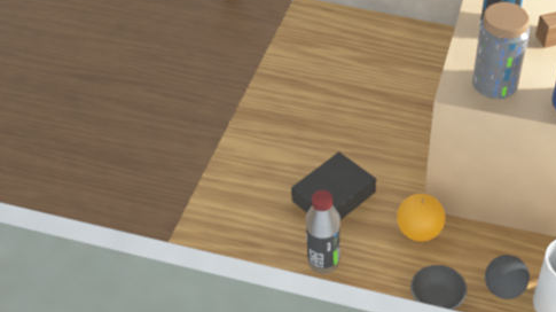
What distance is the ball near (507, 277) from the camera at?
4.5 feet
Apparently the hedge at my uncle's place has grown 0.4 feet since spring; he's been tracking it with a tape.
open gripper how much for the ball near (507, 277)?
0.2 feet
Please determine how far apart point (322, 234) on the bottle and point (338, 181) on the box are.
0.6 feet
